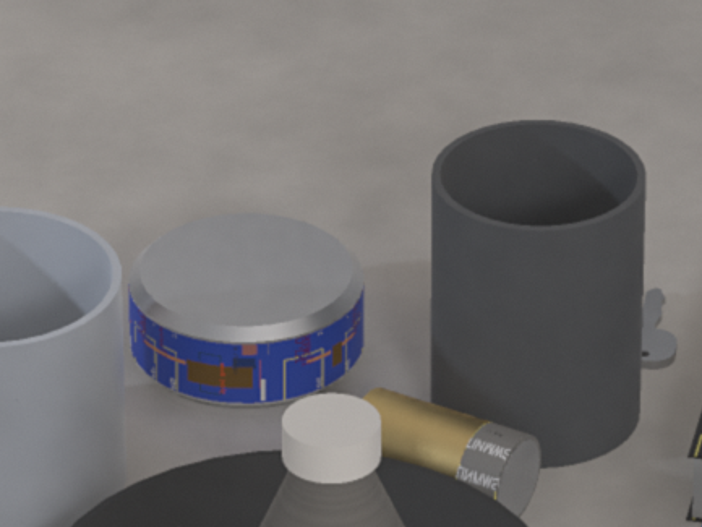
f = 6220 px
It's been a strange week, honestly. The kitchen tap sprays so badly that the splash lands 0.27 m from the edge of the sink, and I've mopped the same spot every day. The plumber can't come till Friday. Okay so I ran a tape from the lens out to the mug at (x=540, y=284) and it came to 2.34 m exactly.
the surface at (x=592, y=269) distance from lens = 2.34 m
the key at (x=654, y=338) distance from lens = 2.45 m
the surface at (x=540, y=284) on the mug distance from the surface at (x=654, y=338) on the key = 0.13 m
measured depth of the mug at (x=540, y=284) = 2.34 m
